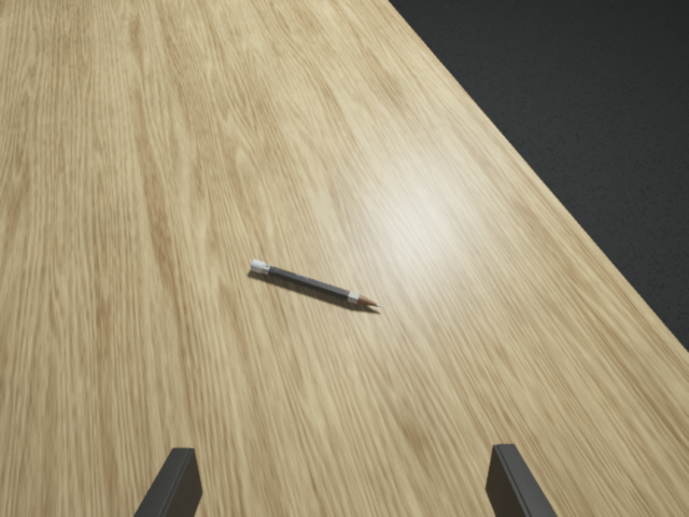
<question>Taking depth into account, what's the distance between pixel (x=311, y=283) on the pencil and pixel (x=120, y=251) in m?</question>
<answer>0.131 m</answer>
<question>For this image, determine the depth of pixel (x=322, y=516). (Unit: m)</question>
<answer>0.182 m</answer>
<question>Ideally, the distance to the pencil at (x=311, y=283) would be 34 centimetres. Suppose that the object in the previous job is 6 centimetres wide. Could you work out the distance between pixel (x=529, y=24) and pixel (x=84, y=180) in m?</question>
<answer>2.348 m</answer>
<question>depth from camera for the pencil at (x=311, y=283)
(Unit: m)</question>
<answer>0.242 m</answer>
